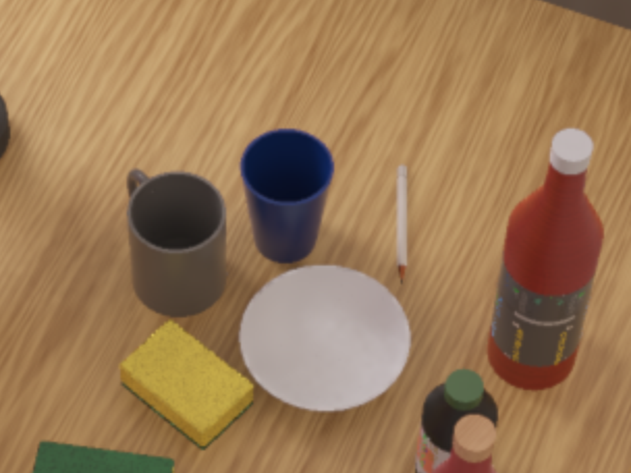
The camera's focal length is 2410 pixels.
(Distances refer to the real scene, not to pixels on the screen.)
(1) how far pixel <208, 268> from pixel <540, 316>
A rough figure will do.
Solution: Around 29 centimeters.
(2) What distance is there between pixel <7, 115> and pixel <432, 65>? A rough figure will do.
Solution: Around 39 centimeters.
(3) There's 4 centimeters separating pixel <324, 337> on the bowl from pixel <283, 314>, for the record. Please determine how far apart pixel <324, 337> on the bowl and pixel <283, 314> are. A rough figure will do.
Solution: 4 centimeters.
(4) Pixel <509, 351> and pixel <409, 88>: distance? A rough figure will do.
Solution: Around 32 centimeters.
